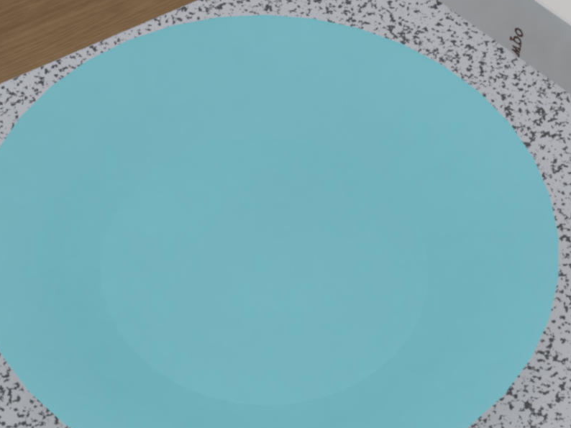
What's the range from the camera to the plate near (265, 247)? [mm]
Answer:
Estimated at 755 mm.
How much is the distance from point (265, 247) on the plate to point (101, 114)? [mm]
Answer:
Roughly 79 mm.
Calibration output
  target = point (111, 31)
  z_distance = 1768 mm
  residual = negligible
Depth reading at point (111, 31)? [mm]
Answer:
That's 1768 mm.
